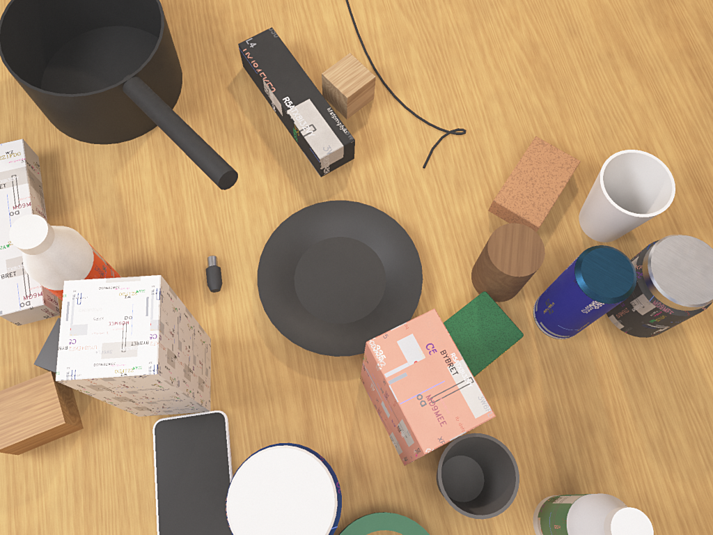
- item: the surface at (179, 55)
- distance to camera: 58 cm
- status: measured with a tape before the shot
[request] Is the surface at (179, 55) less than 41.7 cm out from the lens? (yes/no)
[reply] No.
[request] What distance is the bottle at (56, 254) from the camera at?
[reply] Approx. 40 cm.
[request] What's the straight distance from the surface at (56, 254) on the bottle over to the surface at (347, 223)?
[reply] Approx. 21.6 cm.
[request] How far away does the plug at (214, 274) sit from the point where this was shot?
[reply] Approx. 49.7 cm.
